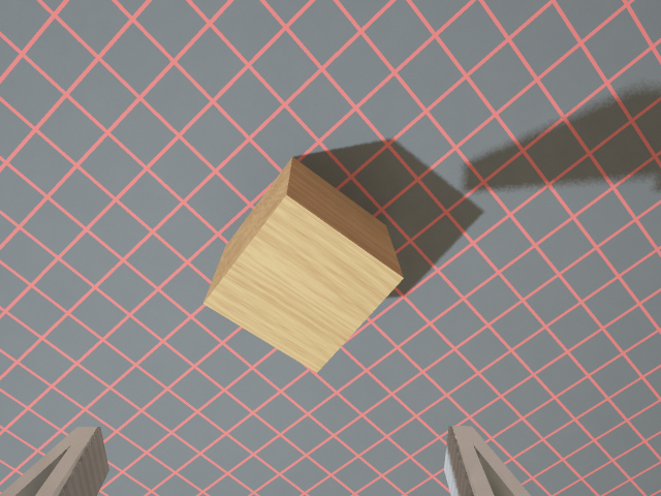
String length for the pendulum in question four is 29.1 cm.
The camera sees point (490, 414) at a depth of 28.3 cm.
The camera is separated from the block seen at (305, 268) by 18.7 cm.
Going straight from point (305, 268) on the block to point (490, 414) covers 15.9 cm.
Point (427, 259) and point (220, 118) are 11.2 cm apart.
